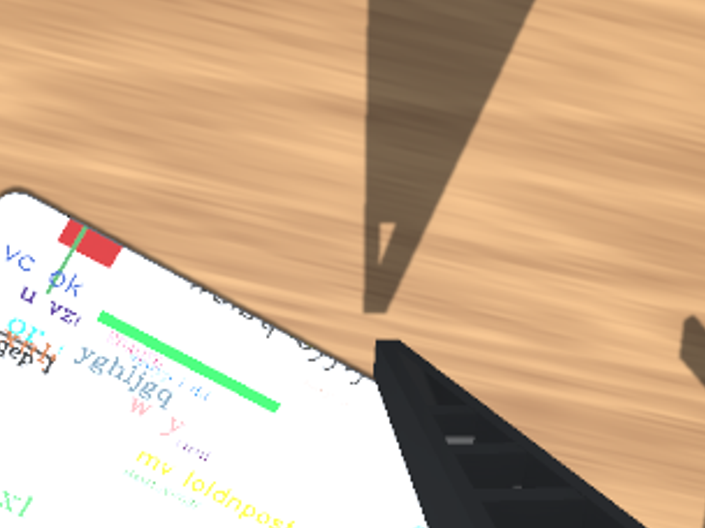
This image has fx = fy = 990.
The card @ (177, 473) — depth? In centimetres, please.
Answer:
13.4
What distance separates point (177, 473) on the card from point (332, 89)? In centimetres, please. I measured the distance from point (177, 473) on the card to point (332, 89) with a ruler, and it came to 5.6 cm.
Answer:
5.6
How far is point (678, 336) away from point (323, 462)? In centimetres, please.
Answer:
4.9
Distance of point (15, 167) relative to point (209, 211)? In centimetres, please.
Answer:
2.5
